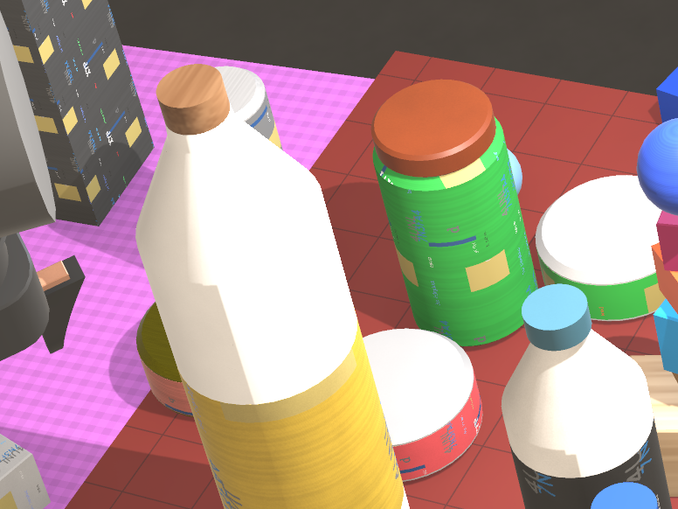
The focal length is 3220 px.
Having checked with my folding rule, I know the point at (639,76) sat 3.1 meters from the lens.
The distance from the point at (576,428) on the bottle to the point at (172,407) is 0.32 meters.
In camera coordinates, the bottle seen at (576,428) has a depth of 1.44 meters.
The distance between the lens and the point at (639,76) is 3.1 meters.
